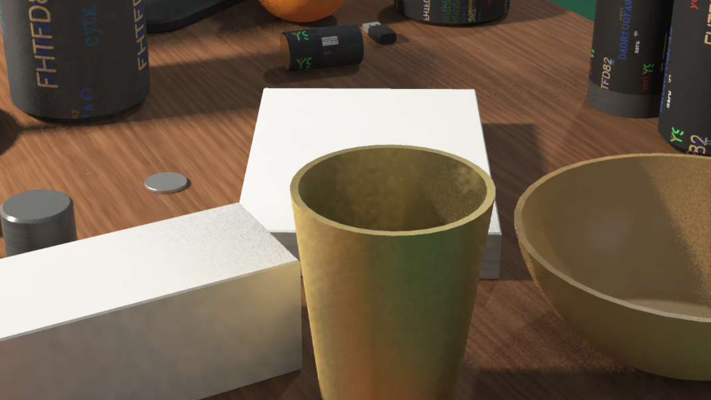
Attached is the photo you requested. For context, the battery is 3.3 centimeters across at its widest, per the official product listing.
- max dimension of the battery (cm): 7.1
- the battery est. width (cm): 3.3
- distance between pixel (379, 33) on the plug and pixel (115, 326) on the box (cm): 58.8
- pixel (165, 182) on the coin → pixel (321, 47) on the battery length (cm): 24.5
